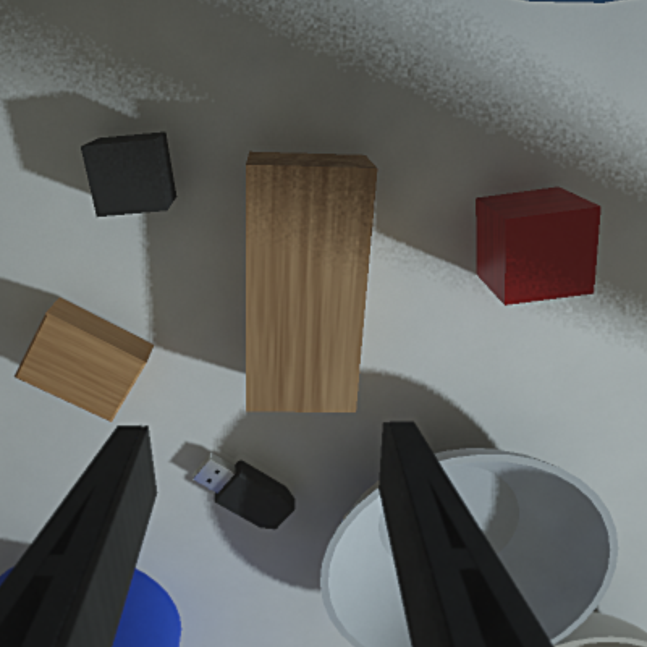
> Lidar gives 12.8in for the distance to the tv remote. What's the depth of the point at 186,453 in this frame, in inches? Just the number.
9
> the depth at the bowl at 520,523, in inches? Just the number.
9.9
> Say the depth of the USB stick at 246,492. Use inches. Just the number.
8.9
